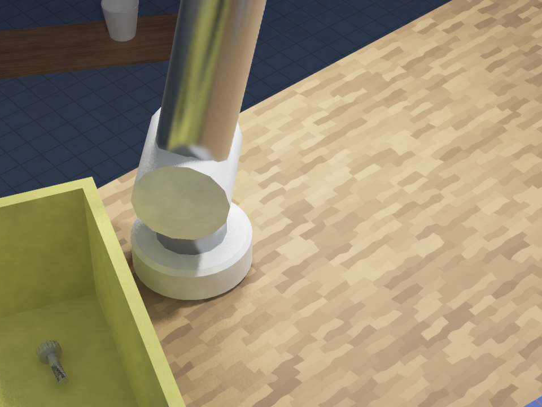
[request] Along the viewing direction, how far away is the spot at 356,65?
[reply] 129.2 centimeters
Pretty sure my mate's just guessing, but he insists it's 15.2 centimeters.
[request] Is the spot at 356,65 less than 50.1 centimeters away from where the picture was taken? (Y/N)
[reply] N
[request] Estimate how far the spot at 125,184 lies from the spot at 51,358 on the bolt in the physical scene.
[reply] 22.3 centimeters
